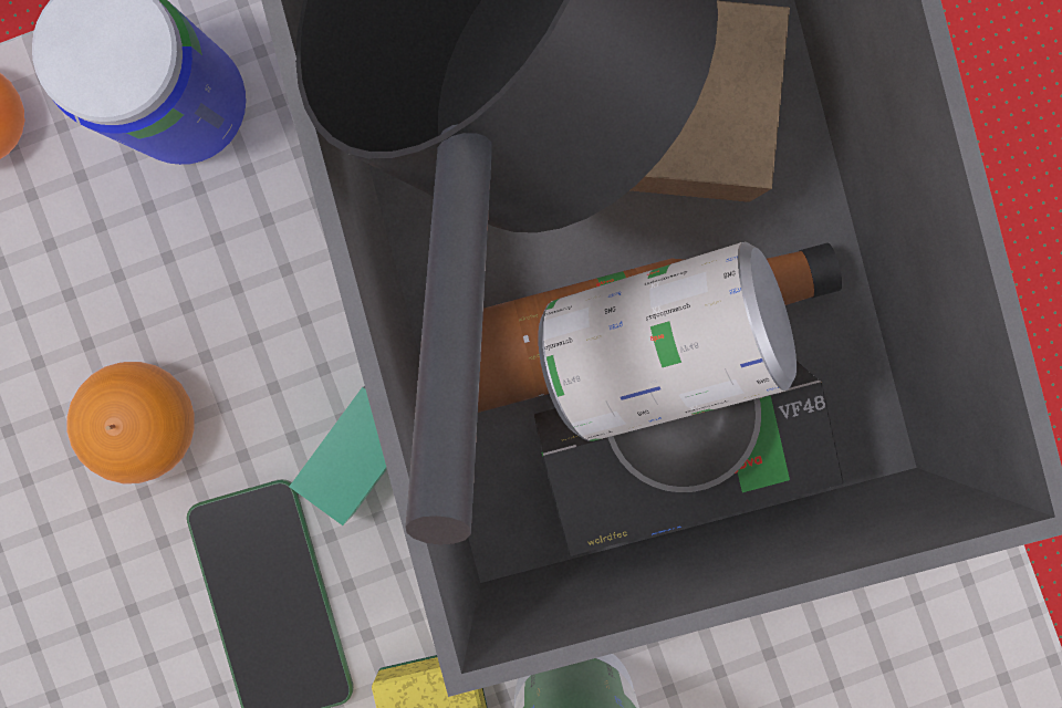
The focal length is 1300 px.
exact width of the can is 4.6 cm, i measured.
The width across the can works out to 4.6 cm.
